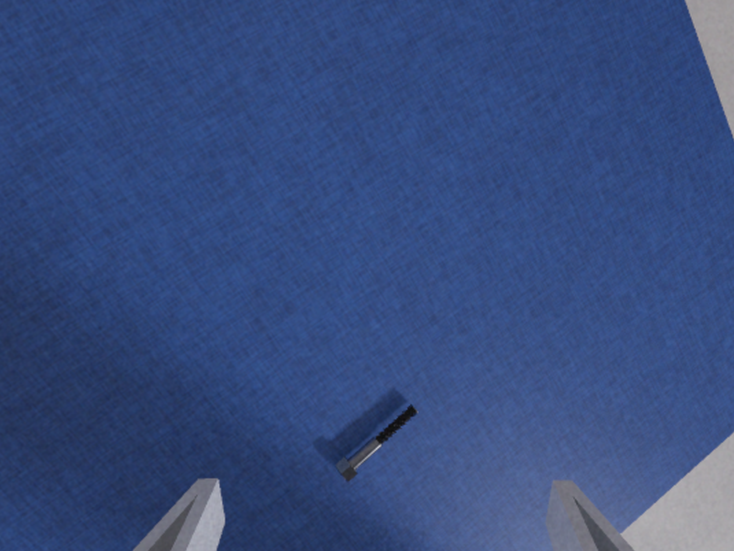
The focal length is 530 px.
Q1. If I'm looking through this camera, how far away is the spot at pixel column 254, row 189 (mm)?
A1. 217

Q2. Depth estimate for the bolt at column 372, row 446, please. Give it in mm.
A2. 237

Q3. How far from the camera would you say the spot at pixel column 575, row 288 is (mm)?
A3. 266

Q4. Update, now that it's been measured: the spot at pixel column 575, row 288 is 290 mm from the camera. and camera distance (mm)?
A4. 290

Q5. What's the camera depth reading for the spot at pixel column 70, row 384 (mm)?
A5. 225

